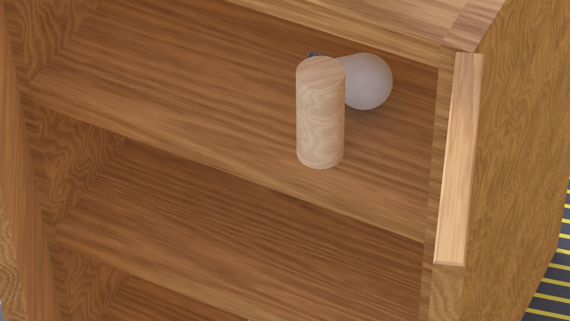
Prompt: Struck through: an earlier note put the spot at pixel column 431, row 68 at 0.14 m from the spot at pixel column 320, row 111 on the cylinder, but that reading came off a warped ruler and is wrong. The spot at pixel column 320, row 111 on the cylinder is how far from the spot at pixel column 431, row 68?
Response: 0.121 m

